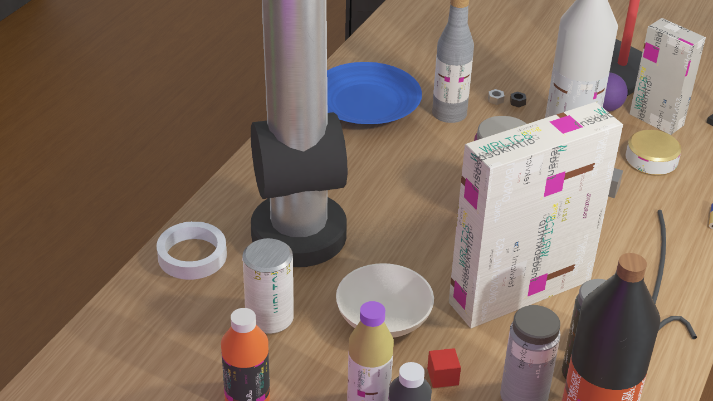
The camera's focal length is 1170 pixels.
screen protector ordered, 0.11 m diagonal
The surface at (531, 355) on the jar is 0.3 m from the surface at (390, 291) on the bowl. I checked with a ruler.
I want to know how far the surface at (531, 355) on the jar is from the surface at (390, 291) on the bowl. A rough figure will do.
0.3 m
